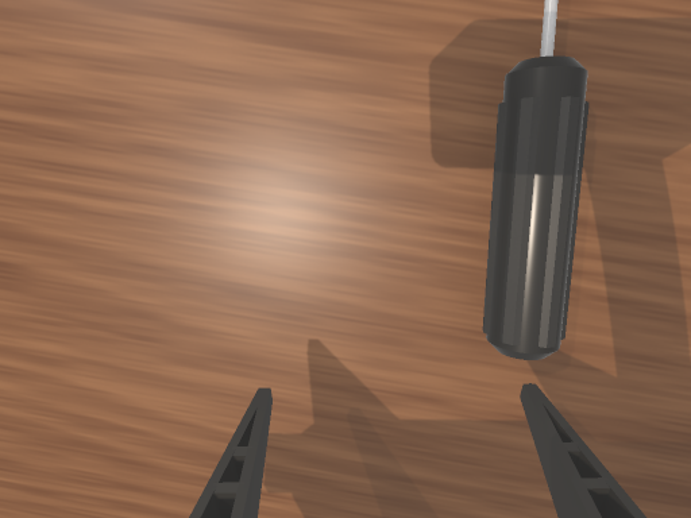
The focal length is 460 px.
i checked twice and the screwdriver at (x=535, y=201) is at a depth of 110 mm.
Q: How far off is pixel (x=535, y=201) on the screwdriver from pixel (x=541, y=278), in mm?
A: 19
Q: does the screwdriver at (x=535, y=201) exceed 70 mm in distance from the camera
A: Yes
